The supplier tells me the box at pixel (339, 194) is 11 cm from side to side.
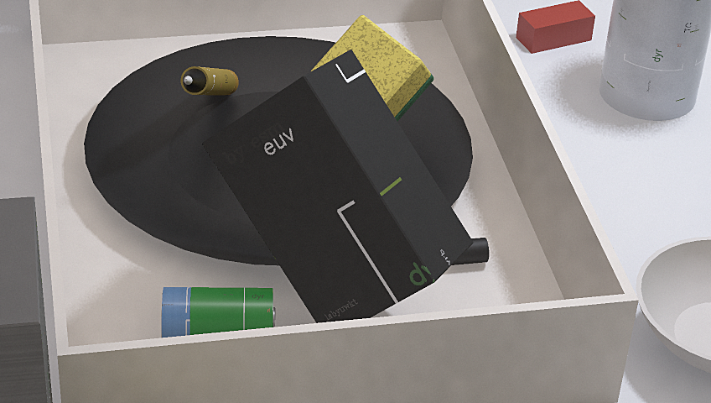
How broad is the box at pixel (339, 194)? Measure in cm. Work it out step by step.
True span = 11.0 cm (given)
Answer: 11.0 cm
